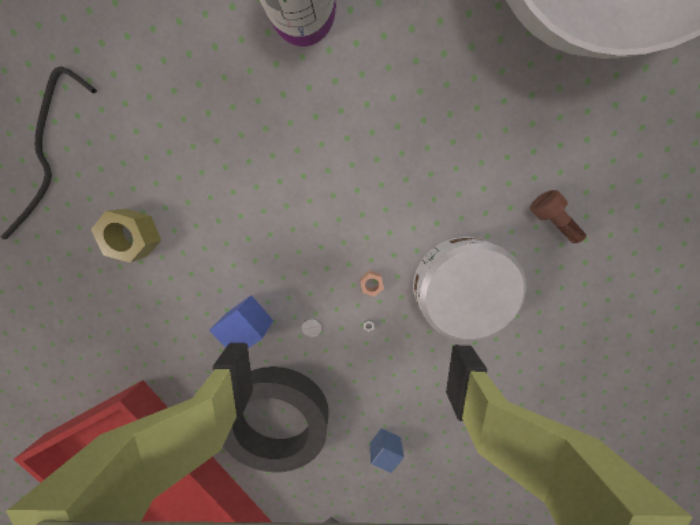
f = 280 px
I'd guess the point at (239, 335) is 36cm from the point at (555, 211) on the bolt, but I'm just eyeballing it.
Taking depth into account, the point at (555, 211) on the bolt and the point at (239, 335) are 27.4cm apart.
